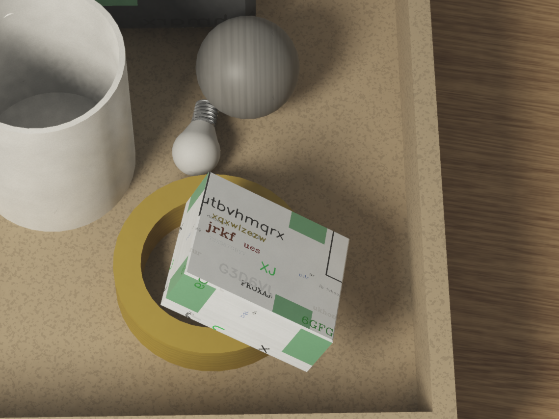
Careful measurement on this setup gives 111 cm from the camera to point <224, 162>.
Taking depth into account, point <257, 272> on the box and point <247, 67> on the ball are 13 cm apart.
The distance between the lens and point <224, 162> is 111 cm.
